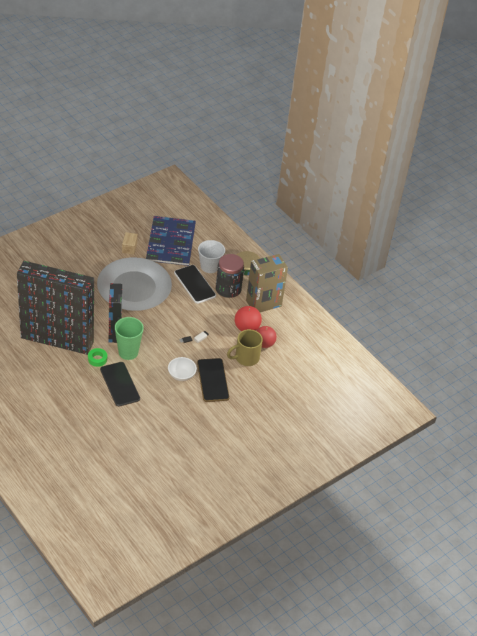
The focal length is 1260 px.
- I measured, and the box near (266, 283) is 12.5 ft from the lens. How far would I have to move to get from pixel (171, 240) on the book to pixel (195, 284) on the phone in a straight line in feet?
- It comes to 0.7 ft.
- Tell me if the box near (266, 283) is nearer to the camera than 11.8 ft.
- no
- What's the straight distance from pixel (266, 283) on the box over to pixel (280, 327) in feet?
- 0.5 ft
